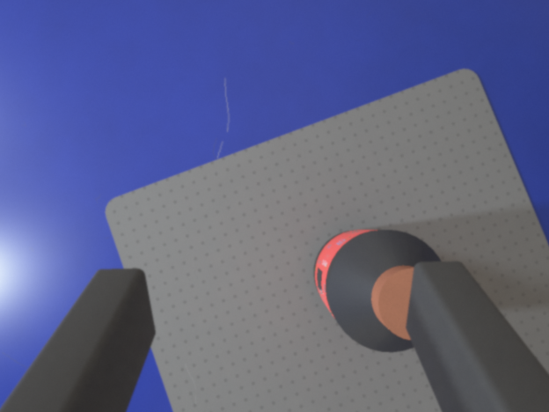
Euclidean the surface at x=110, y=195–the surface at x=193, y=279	8.9 centimetres.
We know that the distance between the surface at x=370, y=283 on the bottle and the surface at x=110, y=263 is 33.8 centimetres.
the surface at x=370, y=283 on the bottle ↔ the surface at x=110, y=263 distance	33.8 centimetres.
